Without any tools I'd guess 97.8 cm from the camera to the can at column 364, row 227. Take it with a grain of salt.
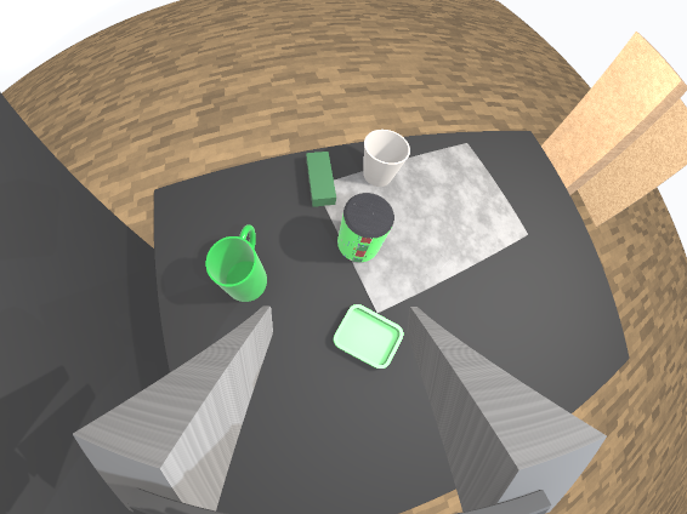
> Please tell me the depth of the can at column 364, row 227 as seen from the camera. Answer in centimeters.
40.7 cm
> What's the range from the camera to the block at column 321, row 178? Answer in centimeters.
52.7 cm
